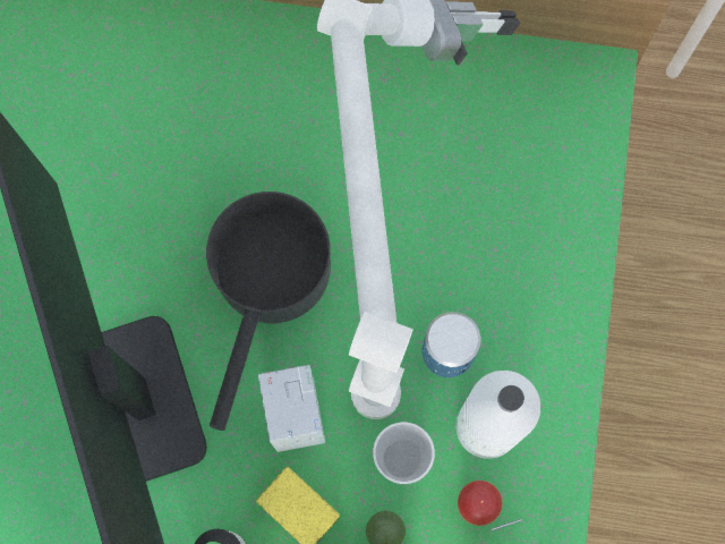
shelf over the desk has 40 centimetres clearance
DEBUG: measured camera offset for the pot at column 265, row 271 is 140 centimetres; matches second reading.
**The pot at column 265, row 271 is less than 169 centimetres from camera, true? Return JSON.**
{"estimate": true}

